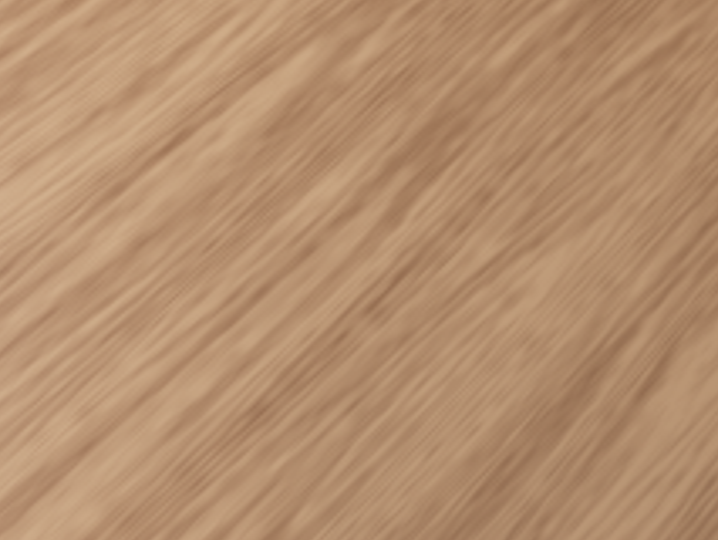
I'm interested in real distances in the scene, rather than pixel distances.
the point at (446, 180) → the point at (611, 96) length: 6.4 centimetres.
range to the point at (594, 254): 35.1 centimetres.
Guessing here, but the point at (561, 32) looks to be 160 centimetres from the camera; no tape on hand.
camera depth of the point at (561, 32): 37.6 centimetres.
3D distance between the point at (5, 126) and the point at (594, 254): 17.4 centimetres.
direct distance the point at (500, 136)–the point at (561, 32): 4.4 centimetres.
